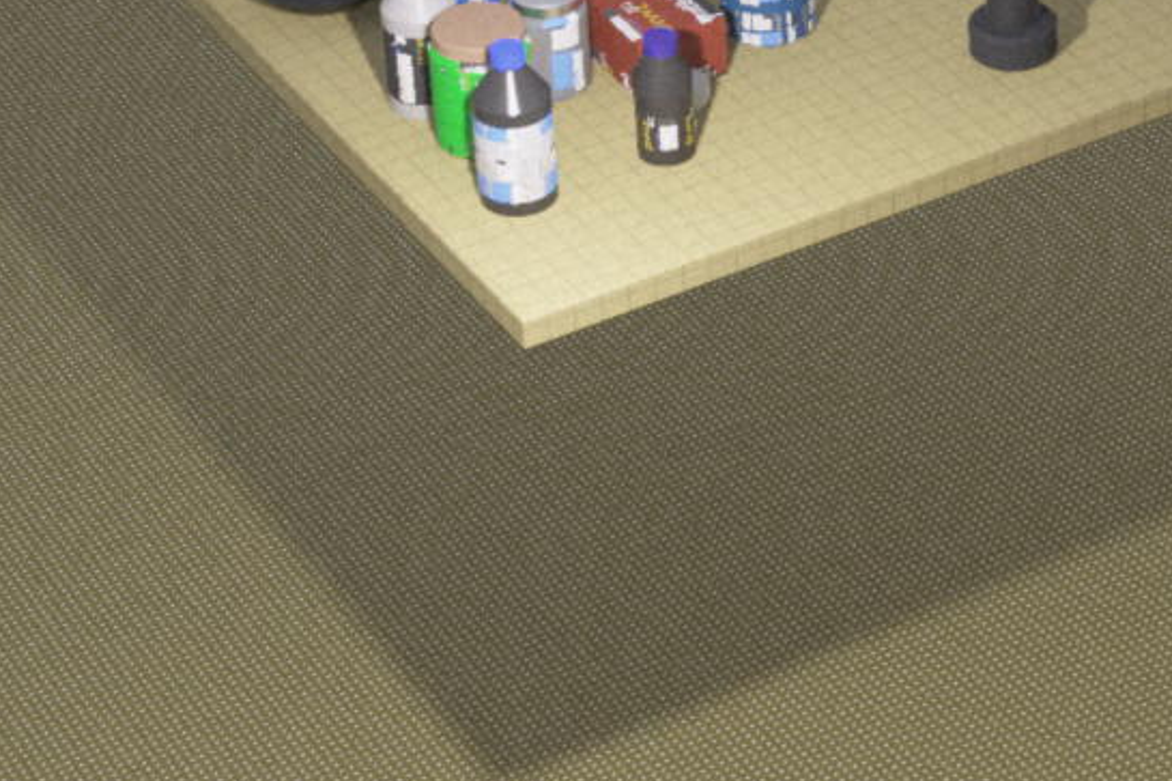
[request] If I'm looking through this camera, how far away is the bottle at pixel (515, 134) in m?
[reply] Approx. 4.02m.
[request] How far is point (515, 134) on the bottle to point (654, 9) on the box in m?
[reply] Approx. 0.26m.
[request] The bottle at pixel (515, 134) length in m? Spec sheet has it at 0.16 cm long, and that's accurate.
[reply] I think there's been a mix-up: it looks like 0.16m, not 0.16 cm.
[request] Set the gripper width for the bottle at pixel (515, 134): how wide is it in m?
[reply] Approx. 0.07m.
